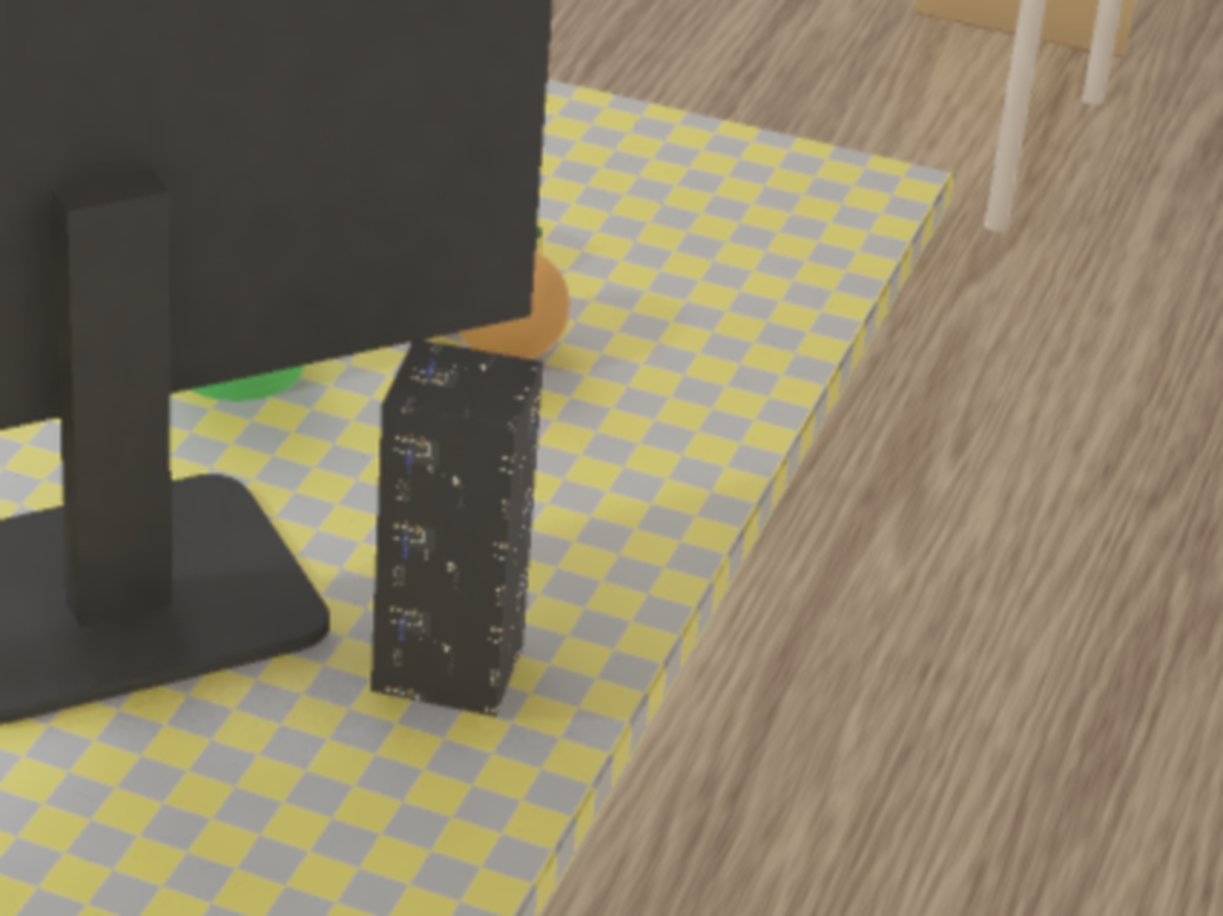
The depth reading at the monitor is 5 ft.
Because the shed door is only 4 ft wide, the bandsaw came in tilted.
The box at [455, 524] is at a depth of 5 ft.
